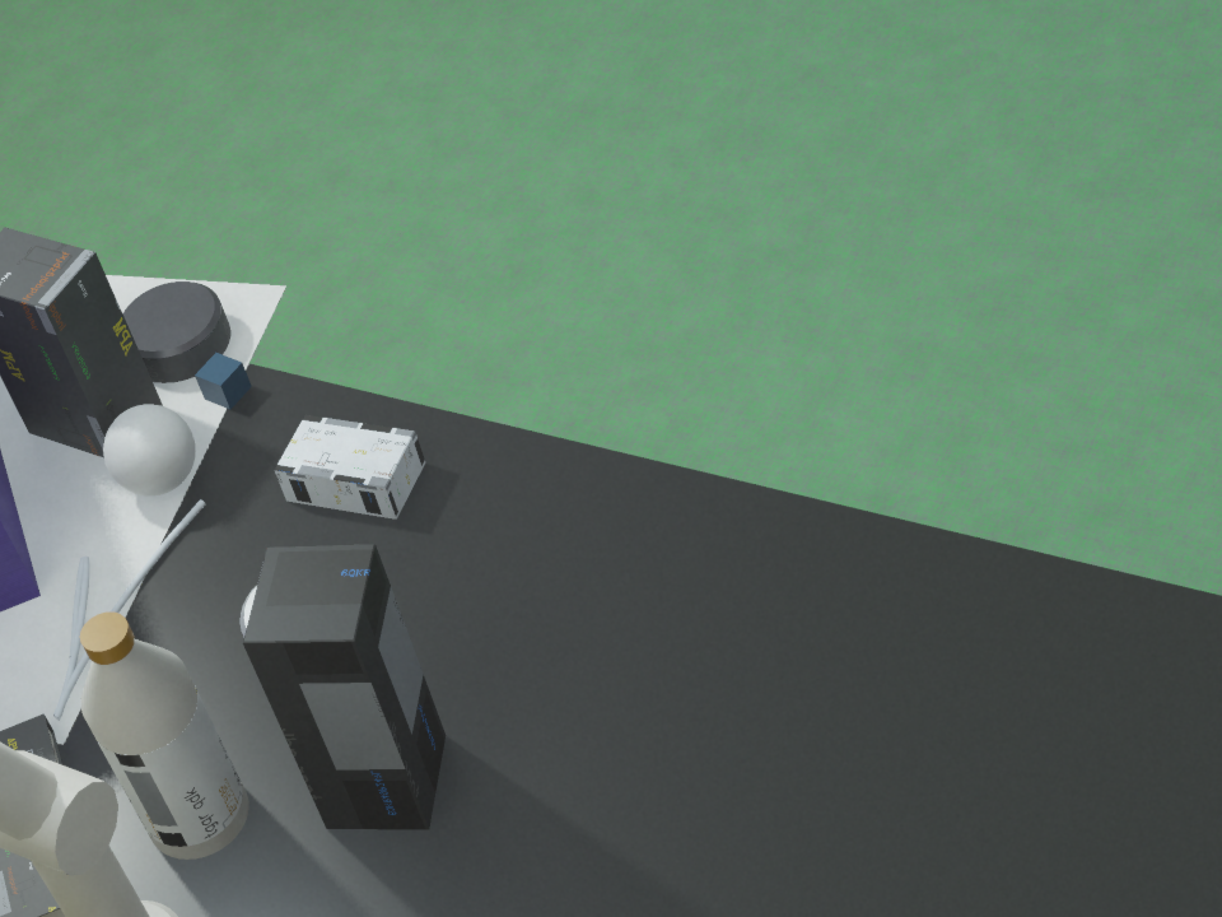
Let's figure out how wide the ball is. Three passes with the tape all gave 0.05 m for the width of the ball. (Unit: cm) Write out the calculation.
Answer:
Real size: about 5.0 cm (as stated)
There's nothing to calculate: the width is 5.0 cm.
